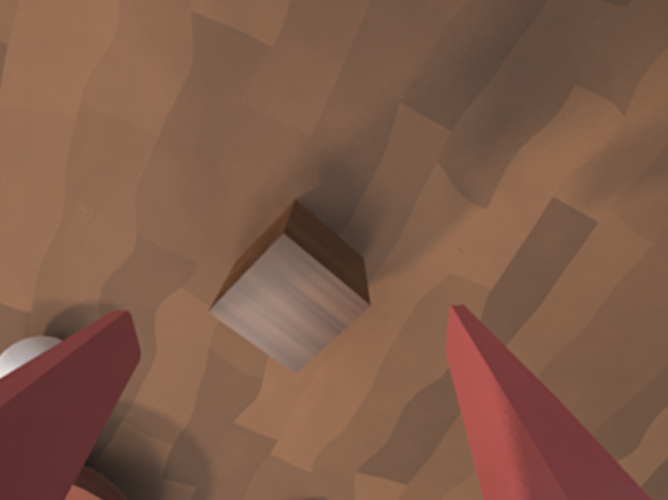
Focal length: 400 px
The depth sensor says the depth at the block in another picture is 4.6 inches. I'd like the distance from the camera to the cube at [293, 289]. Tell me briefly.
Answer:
I'd estimate 5.2 inches.
